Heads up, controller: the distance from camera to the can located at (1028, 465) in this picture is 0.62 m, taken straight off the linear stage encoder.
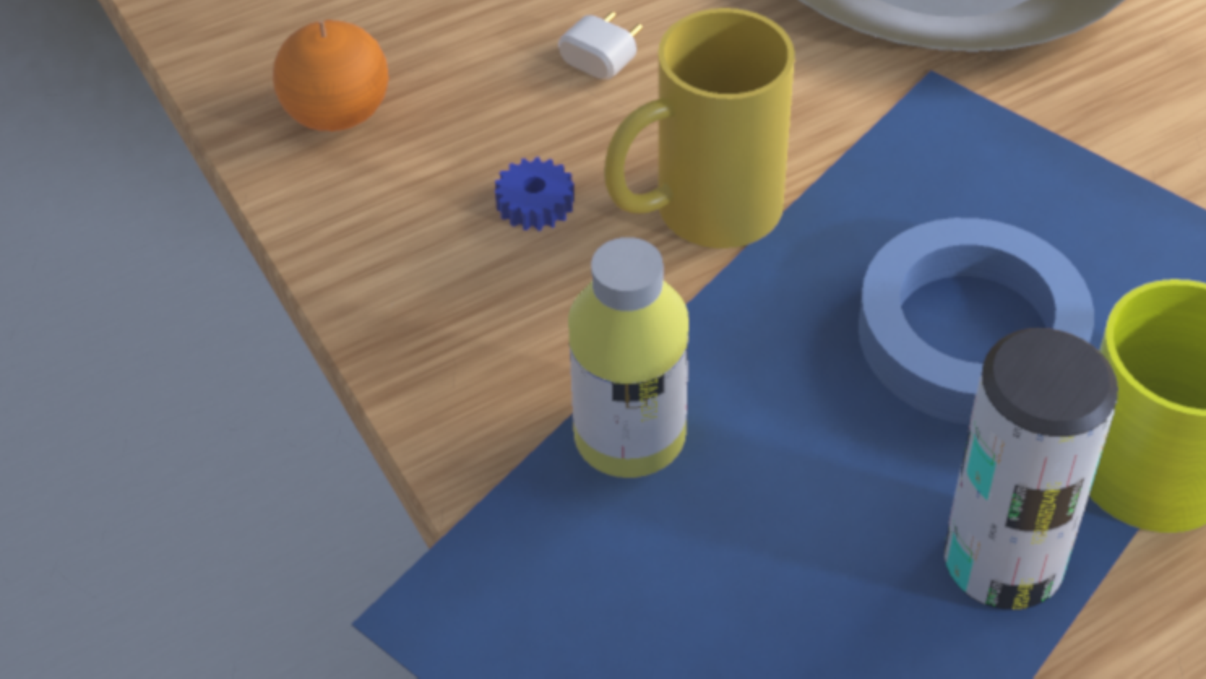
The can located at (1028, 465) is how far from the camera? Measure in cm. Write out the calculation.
Depth = 62.0 cm (your figure)
There's nothing to calculate: the depth is 62.0 cm.
